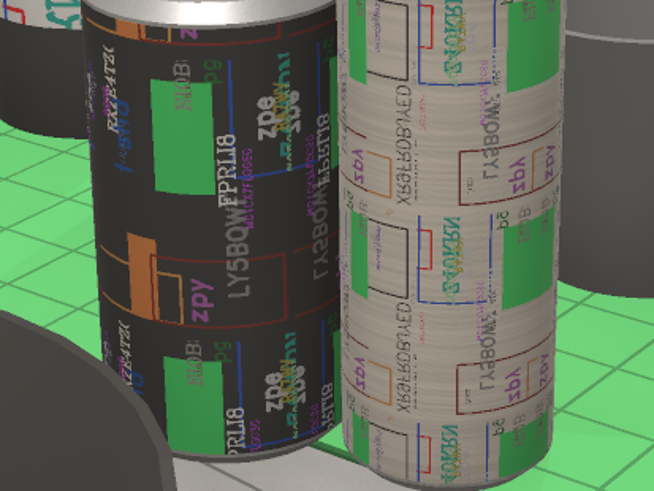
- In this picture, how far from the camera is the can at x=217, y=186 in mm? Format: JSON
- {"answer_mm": 531}
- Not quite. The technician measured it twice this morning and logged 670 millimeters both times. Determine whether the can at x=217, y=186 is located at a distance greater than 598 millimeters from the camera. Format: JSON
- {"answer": true}
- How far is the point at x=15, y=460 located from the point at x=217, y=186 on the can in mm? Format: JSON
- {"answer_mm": 104}
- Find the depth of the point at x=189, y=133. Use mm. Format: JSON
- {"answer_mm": 664}
